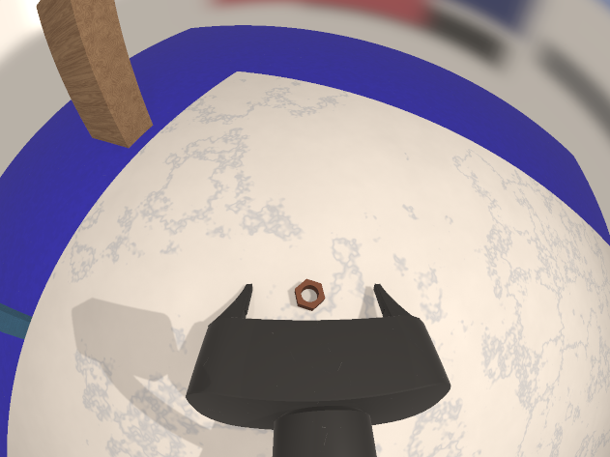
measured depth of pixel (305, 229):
19.8 cm
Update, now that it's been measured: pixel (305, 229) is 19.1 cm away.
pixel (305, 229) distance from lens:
19.1 cm
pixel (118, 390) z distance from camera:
10.9 cm
